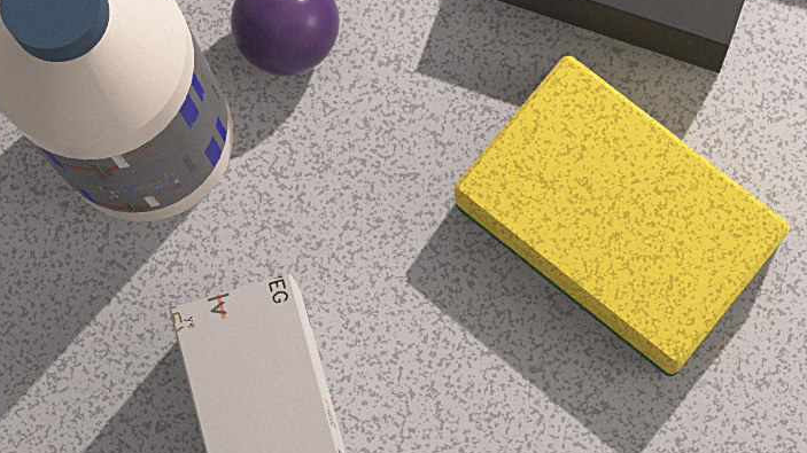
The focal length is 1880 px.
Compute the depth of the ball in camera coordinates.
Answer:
67.1 cm.
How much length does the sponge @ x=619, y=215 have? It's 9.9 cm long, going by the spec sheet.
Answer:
9.9 cm.
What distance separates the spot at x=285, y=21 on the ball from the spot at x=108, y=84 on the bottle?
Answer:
10.4 cm.
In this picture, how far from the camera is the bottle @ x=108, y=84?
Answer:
56.3 cm.
